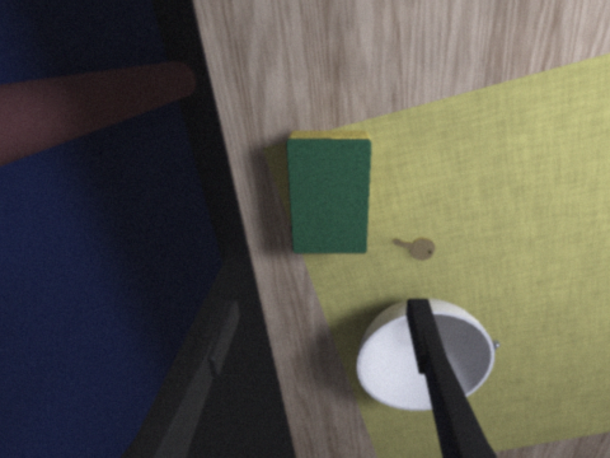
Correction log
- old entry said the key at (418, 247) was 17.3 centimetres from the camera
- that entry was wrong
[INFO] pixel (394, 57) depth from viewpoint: 25.3 centimetres
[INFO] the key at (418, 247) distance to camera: 31.7 centimetres
